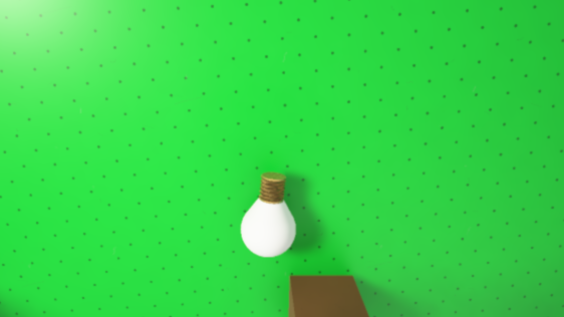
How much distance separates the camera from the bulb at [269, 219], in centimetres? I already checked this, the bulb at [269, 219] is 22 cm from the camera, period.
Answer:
22
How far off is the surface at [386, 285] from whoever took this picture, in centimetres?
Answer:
26.6
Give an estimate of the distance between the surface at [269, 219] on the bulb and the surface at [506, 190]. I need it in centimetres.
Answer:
14.5
